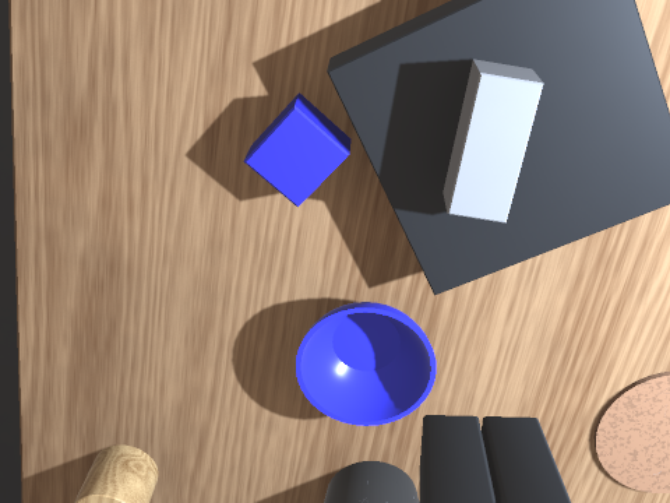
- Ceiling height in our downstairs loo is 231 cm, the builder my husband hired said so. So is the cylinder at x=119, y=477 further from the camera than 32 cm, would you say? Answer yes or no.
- Yes
